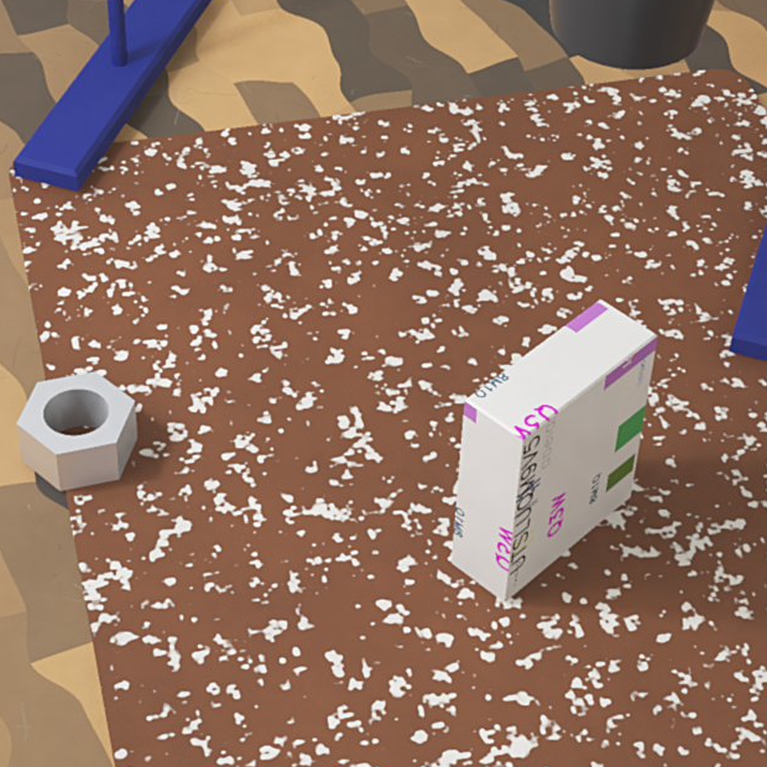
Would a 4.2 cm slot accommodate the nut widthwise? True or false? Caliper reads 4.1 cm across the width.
True
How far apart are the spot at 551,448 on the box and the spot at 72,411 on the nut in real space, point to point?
18.8 cm
